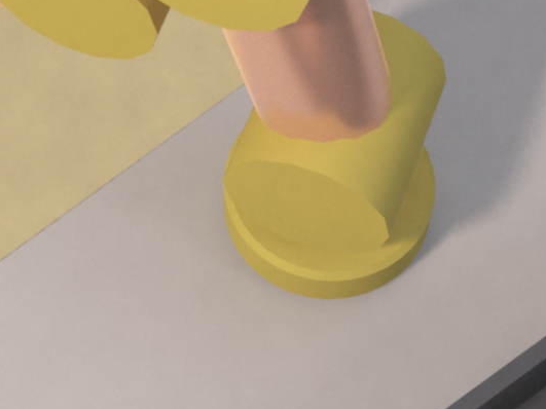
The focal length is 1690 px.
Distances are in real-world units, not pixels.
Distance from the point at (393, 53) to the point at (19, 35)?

1118 millimetres

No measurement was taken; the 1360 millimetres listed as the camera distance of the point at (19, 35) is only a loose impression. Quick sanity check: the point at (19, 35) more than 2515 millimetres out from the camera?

no

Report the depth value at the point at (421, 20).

1059 millimetres

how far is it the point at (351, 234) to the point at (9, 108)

1061 millimetres

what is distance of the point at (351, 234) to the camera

903 millimetres

